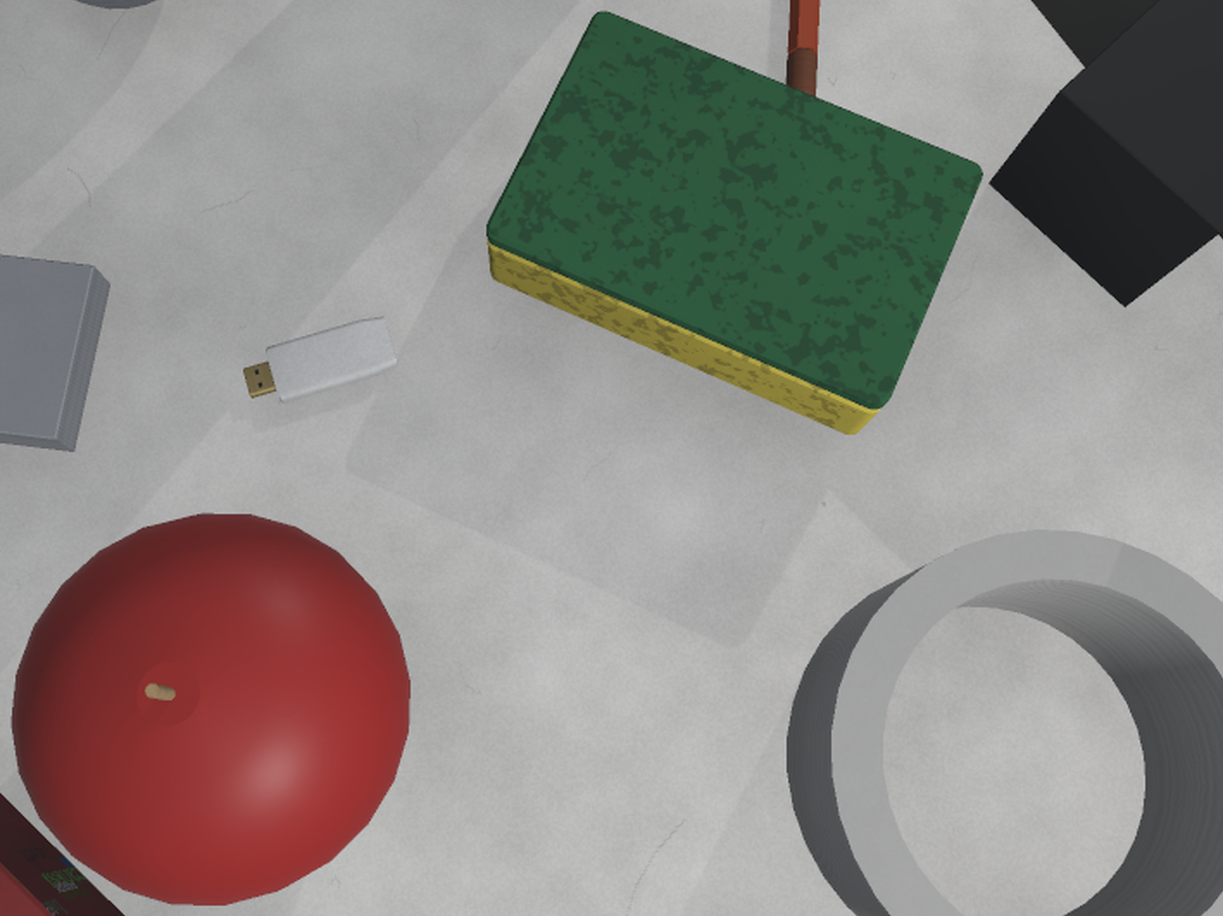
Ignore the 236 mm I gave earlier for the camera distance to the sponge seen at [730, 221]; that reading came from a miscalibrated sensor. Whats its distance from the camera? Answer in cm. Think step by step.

Real span ~ 10.4 cm
Opposite edges: (529, 139), (929, 306)
Span in the image = sqrt((929 - 529)**2 + (306 - 139)**2) = 433 px
Focal length ~ 1260 px
Distance = focal length * real span / span in the image = 1260 * 10.4 / 433 = 30.3 cm
